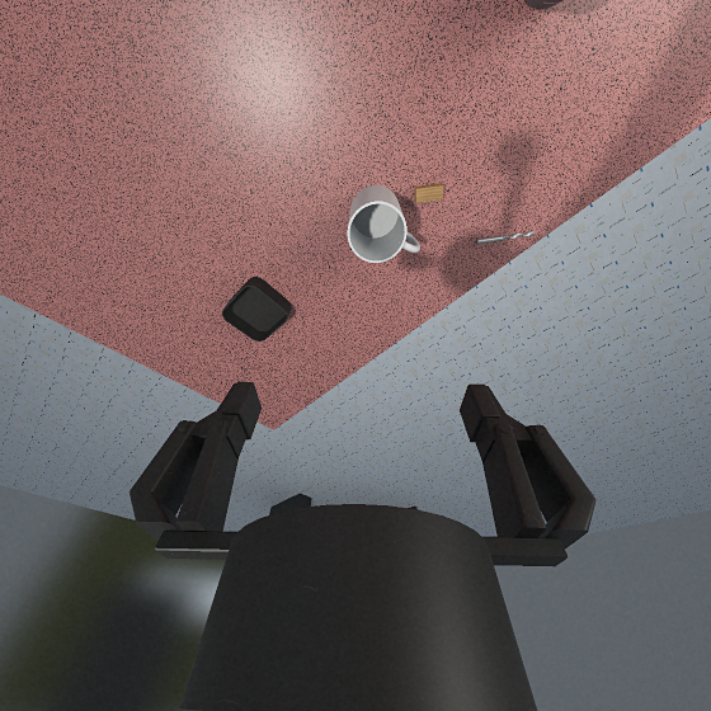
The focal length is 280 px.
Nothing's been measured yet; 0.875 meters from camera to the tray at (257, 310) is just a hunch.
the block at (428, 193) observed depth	0.422 meters
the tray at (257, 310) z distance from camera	0.582 meters
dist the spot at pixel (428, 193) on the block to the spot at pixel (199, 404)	1.969 meters
